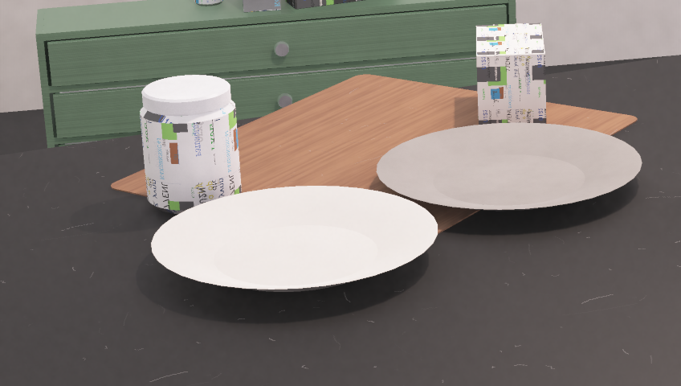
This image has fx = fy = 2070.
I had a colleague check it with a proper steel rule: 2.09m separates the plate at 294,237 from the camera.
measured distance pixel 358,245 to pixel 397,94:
0.52m
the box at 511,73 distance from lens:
2.37m
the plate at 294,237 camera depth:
2.09m
